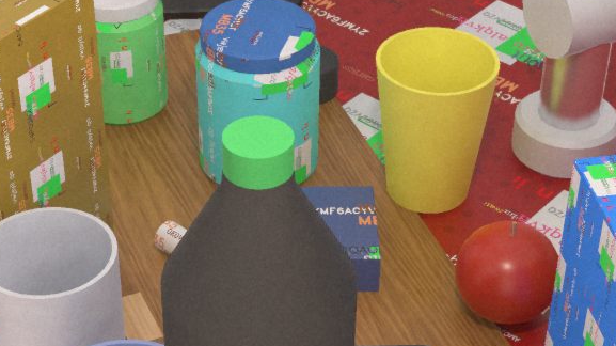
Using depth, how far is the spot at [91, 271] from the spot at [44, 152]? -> 79 mm
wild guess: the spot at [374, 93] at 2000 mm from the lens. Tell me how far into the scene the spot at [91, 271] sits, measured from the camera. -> 922 mm
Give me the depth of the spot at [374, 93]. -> 1200 mm
